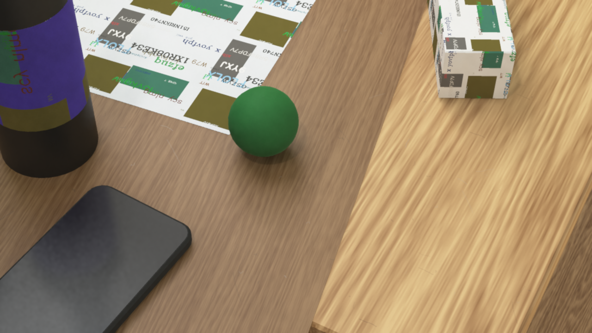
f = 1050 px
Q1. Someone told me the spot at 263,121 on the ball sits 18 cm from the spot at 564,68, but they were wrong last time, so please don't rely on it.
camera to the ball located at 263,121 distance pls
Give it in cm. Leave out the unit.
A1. 61.4

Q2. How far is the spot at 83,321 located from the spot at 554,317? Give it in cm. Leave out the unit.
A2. 122.2

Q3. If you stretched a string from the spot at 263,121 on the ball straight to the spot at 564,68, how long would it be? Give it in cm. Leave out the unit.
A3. 22.1

